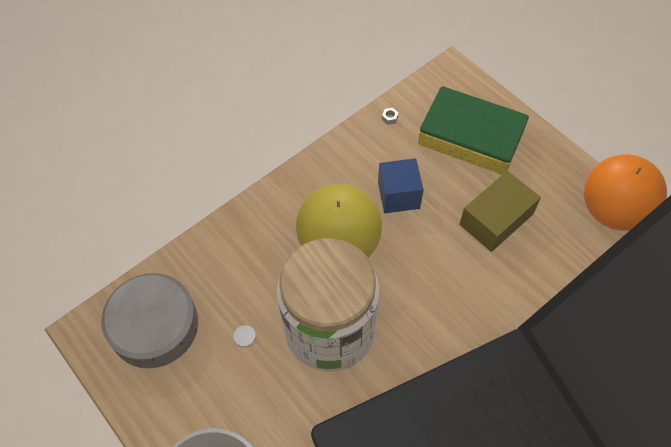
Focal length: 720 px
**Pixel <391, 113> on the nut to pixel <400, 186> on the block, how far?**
around 123 mm

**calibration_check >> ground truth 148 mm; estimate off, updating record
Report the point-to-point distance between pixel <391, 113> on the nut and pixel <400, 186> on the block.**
148 mm

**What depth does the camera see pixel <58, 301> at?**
around 2075 mm

